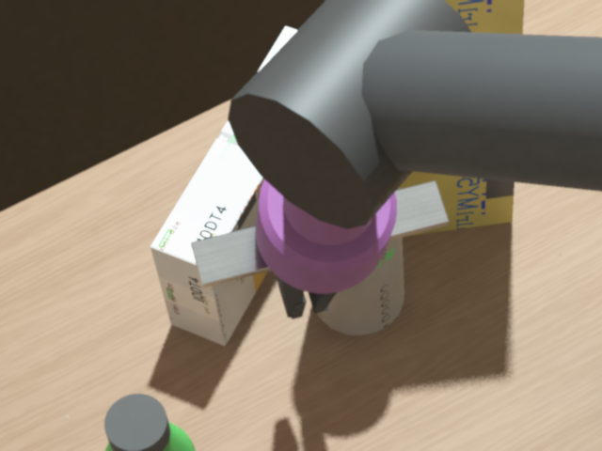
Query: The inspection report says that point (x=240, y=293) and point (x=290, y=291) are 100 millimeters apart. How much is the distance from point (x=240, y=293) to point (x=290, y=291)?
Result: It's 100 millimeters, as stated.
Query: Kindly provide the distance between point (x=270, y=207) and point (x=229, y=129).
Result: Straight line: 160 millimeters.
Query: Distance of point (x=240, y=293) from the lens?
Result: The depth is 768 millimeters.
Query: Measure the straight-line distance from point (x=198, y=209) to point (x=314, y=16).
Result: 236 millimeters
